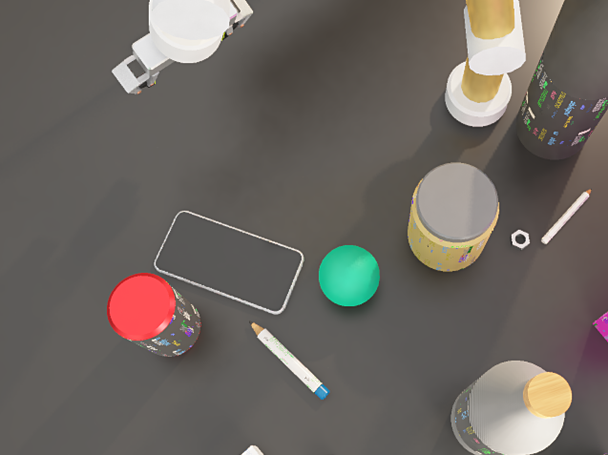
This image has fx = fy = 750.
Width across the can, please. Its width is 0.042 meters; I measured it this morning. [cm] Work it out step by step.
True span ≈ 4.2 cm (from the question)
So the width is 4.2 cm.
